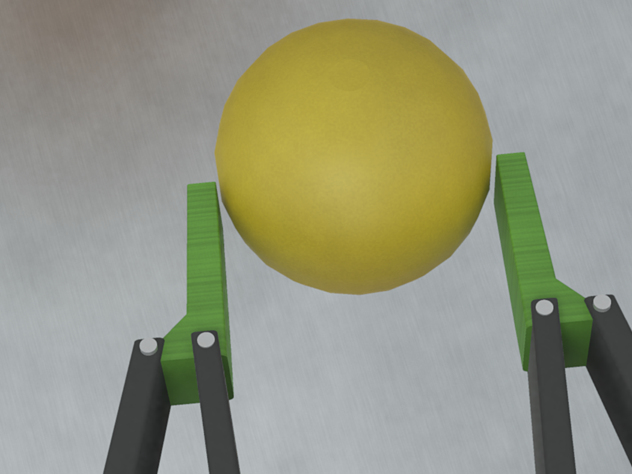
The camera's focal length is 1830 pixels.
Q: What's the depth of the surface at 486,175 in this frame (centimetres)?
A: It's about 50.4 cm away.
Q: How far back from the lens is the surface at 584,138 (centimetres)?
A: Maybe 142.8 cm.
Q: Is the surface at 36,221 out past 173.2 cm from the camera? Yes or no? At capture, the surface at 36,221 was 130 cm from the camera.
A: No.
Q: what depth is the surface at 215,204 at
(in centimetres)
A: The depth is 45.8 cm.
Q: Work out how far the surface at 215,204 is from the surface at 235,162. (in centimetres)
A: Straight line: 1.3 cm.
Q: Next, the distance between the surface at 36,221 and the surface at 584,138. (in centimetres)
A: Straight line: 39.5 cm.
